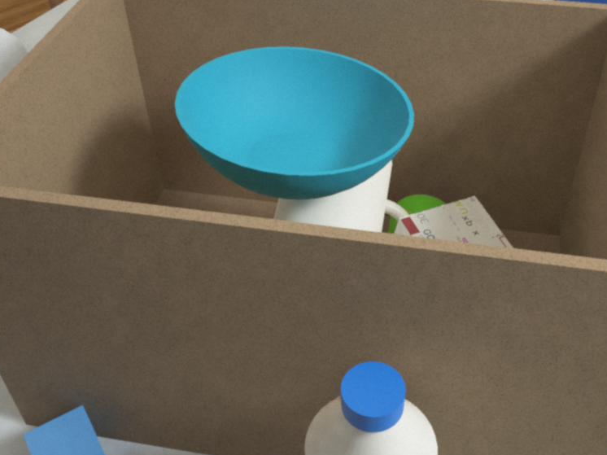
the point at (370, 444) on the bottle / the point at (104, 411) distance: 8.7 in
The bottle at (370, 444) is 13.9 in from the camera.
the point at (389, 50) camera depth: 22 in
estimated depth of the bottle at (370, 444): 13.9 in
